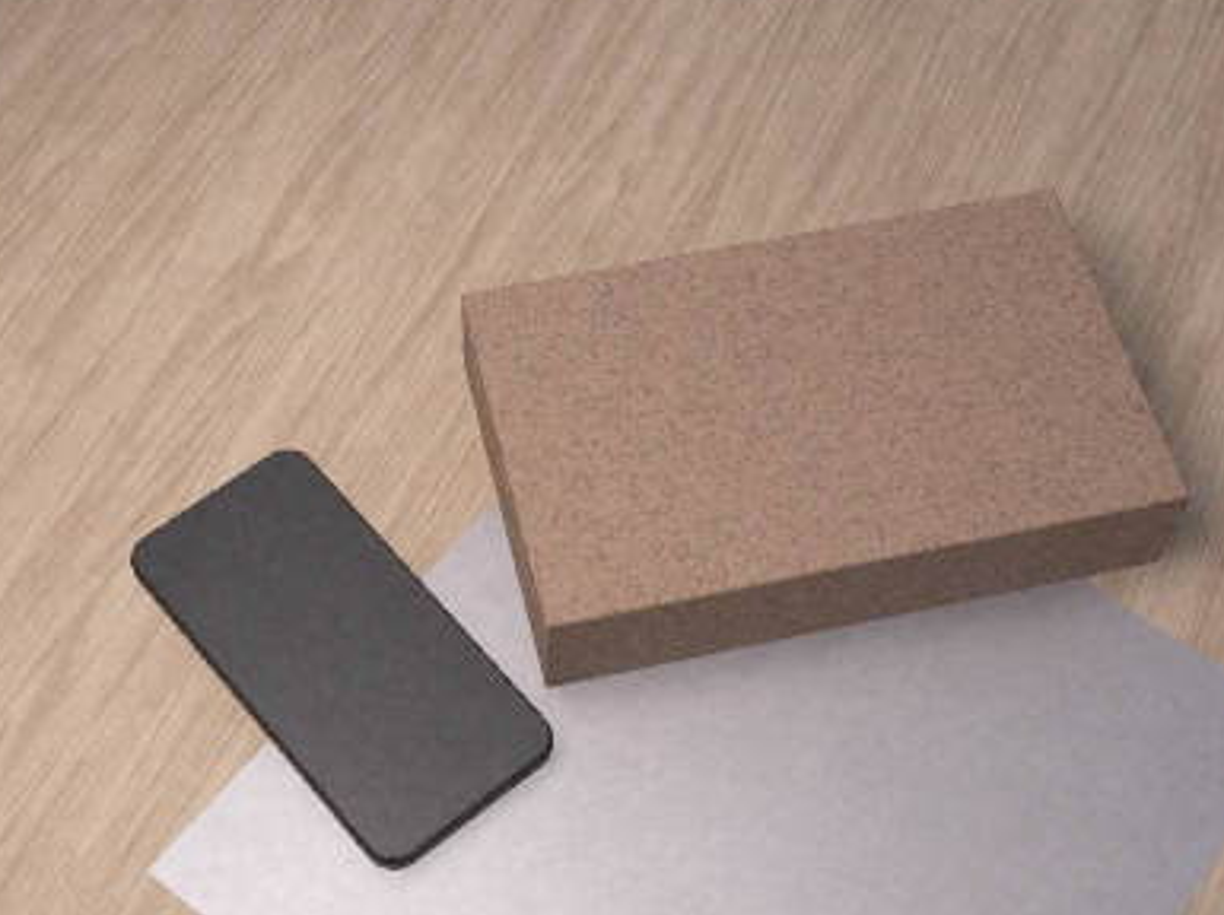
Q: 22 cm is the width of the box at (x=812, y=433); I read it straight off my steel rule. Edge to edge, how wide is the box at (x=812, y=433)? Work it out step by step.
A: Real size = 22.0 cm (given)
There's nothing to calculate: the width is 22.0 cm.
